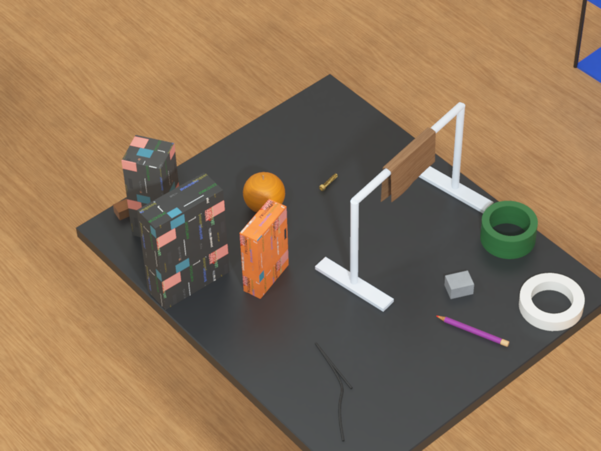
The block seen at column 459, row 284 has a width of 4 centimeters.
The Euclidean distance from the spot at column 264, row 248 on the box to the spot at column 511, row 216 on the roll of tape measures 40 centimeters.
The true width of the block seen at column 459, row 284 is 4 centimeters.
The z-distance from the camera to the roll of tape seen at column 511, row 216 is 247 centimeters.
